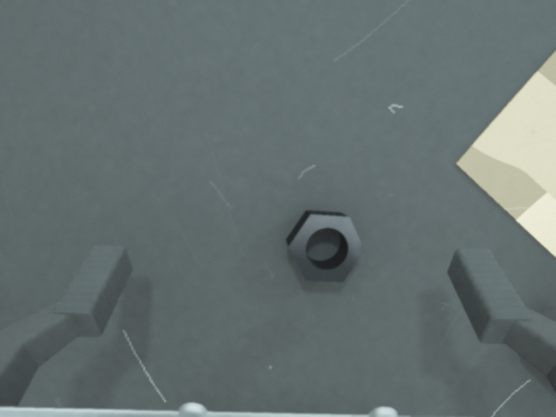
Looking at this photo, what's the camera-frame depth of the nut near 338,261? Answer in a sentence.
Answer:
The camera is 145 millimetres from the nut near 338,261.
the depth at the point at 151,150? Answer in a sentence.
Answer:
The camera is 144 millimetres from the point at 151,150.
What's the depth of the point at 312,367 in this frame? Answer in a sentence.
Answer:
It's roughly 159 millimetres from the lens.
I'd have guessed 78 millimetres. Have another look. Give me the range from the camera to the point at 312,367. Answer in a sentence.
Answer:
That's 159 millimetres.
